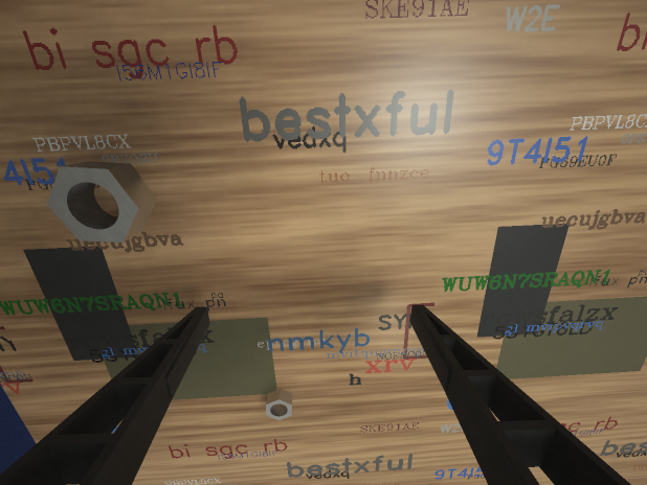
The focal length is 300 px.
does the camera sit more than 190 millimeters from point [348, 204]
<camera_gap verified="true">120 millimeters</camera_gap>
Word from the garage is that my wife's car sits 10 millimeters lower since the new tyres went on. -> No
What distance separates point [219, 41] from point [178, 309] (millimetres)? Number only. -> 108
